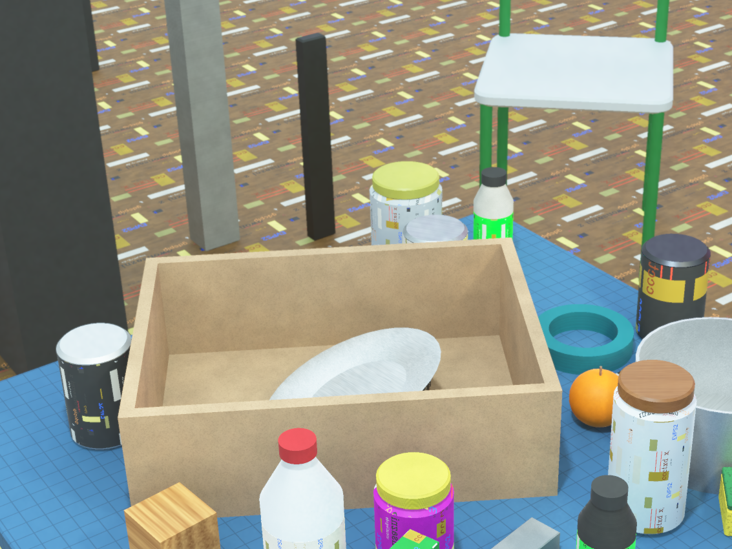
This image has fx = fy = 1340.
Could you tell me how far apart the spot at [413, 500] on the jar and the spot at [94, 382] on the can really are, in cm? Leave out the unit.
37.2
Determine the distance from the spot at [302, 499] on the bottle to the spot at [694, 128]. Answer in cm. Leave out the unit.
311.6
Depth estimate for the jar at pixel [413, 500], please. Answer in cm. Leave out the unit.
111.7
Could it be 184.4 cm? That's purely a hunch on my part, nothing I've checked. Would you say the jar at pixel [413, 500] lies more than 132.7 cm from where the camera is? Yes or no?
no
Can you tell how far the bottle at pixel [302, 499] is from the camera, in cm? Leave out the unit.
104.6
